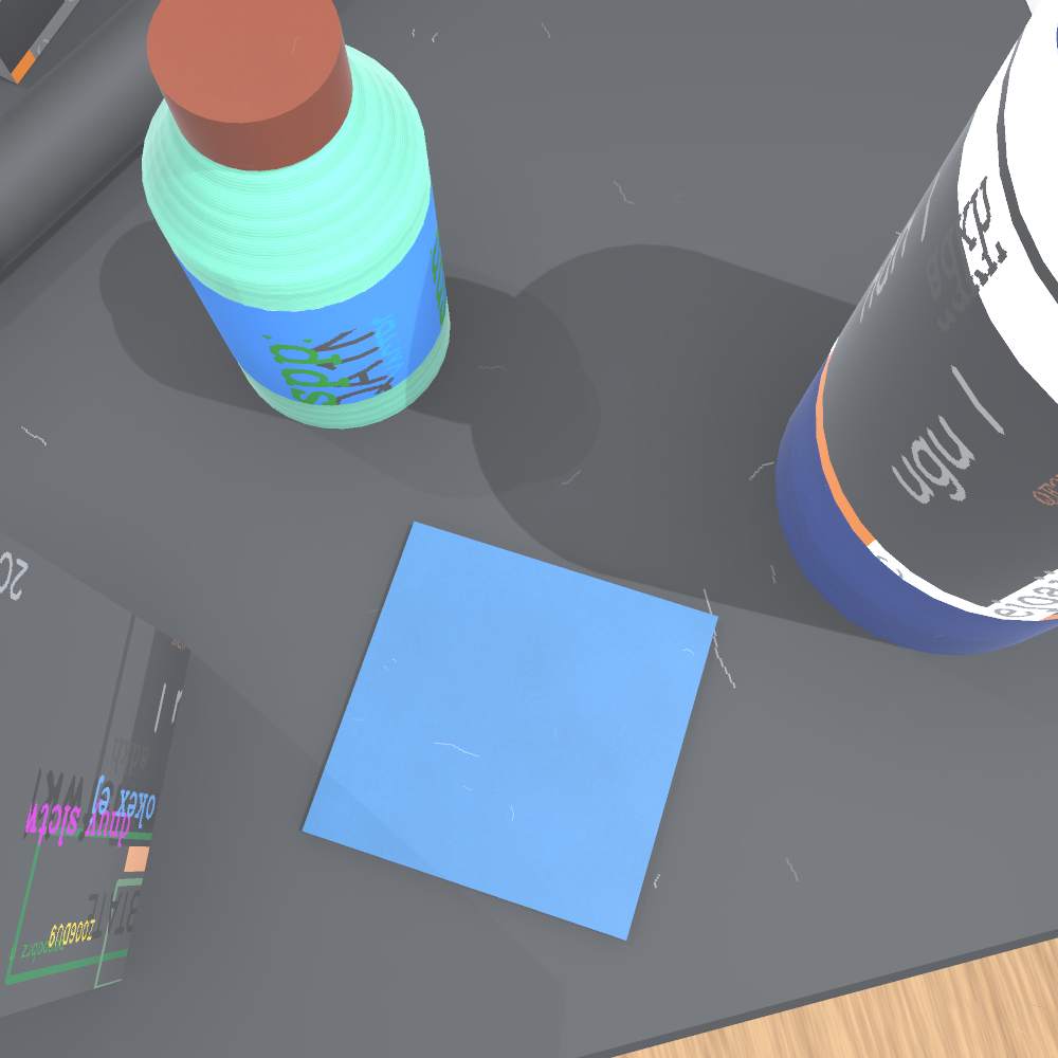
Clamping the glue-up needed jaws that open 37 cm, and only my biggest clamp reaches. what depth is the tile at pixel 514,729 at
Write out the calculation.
Actual span ≈ 7.1 cm
Endpoints: (359, 673), (671, 778)
Span in pixels = √((671 − 359)² + (778 − 673)²) = 329 px
Focal length ≈ 1180 px
Distance = focal length × actual span / span in pixels = 1180 × 7.1 / 329 = 25.5 cm
